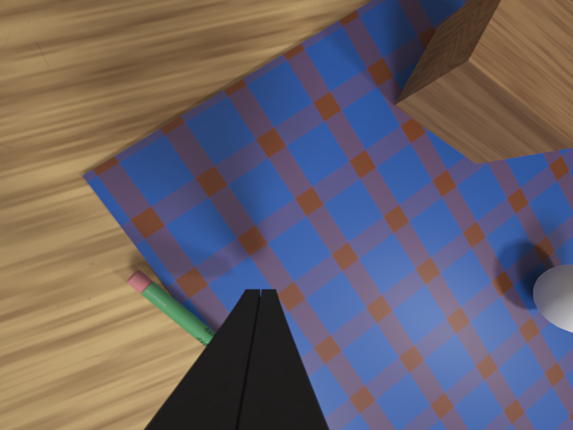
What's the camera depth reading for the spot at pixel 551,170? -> about 20.2 centimeters
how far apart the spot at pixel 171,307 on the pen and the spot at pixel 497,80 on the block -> about 17.9 centimeters
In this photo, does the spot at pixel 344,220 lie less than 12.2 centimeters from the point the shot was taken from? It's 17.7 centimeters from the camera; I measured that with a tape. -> no
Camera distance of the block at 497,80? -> about 12.7 centimeters
